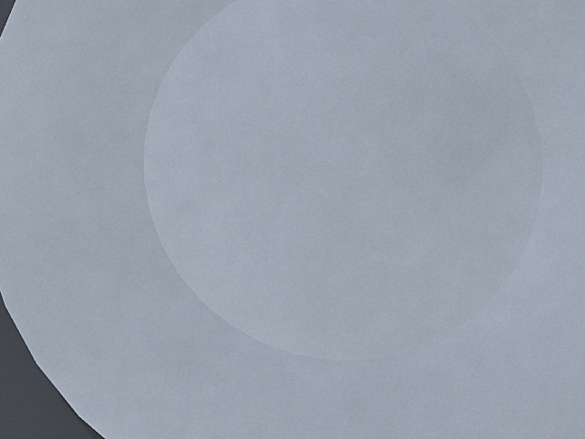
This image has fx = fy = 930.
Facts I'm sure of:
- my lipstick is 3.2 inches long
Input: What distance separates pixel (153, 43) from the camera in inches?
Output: ~10.6 inches
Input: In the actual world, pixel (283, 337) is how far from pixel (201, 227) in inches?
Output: ~1.5 inches
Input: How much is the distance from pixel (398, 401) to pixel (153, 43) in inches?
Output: ~4.8 inches
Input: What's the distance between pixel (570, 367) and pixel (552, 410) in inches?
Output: ~0.5 inches
